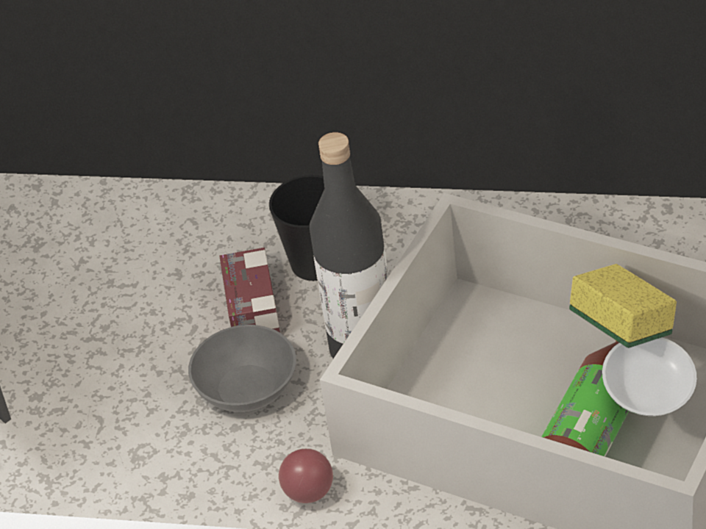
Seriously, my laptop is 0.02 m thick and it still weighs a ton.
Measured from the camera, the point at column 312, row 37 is 2.56 m away.
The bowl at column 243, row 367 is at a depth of 2.22 m.
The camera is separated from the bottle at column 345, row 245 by 2.08 m.
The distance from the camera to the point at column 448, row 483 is 2.06 m.
